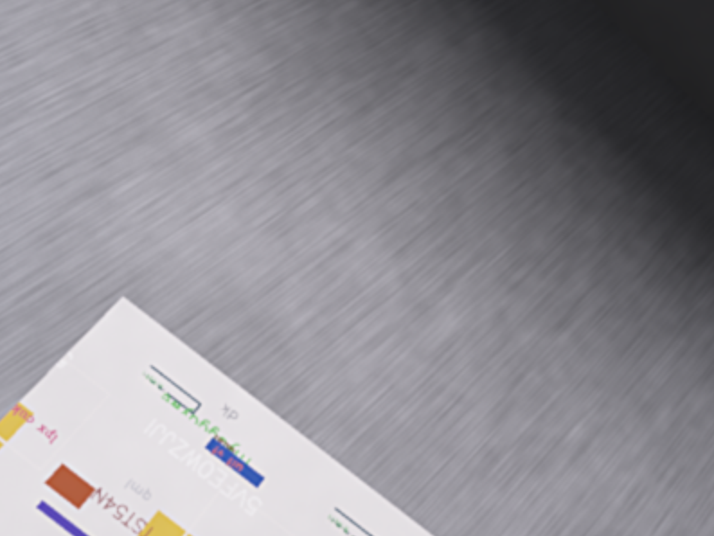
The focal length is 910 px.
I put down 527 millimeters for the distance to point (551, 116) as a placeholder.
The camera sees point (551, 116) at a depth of 550 millimeters.
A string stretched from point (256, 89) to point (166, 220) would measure 98 millimeters.
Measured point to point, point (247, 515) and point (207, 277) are 113 millimeters apart.
